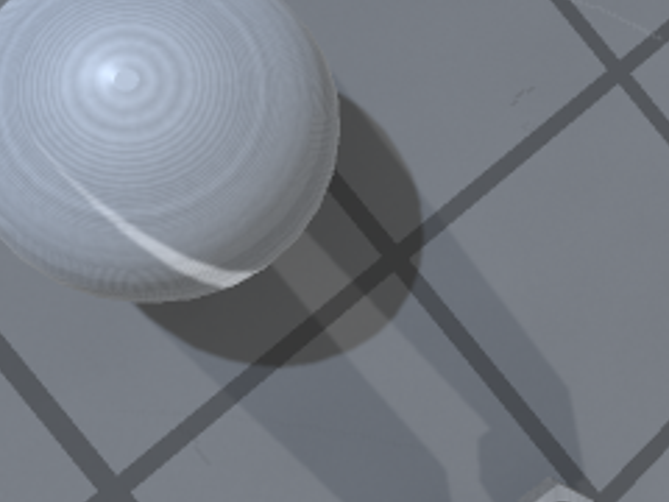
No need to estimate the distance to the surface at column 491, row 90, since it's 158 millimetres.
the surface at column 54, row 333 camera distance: 153 millimetres
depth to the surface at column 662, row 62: 160 millimetres
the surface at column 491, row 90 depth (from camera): 158 millimetres
